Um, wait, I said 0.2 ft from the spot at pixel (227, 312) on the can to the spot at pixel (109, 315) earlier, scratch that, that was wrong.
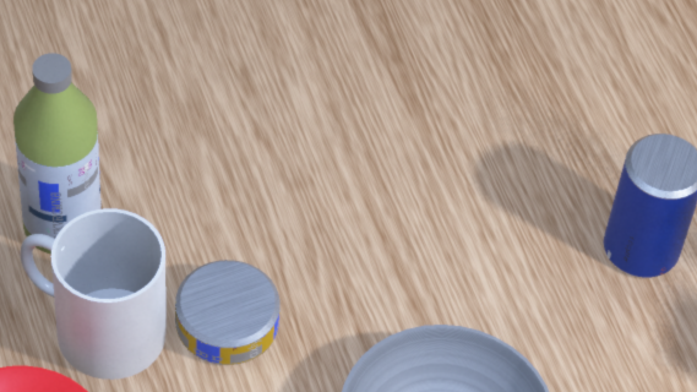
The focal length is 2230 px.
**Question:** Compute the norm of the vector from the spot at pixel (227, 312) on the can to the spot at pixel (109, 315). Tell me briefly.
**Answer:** Straight line: 0.4 ft.

